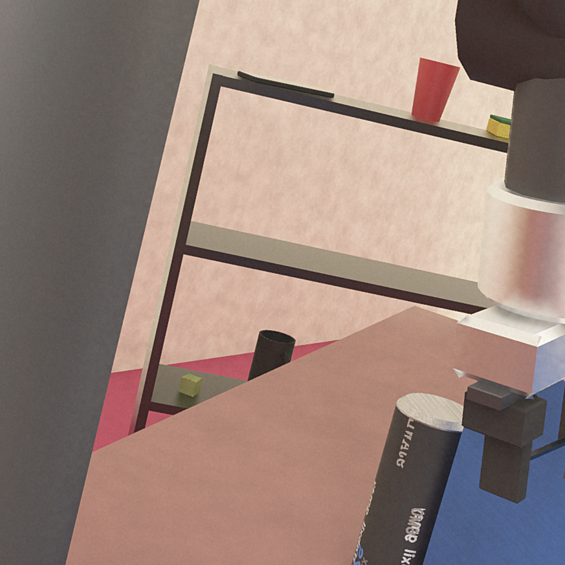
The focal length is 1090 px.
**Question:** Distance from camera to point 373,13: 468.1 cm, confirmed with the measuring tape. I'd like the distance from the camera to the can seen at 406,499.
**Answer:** That's 79.4 cm.

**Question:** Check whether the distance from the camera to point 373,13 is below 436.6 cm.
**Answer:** no

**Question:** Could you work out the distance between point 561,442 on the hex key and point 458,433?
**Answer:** It comes to 22.6 cm.

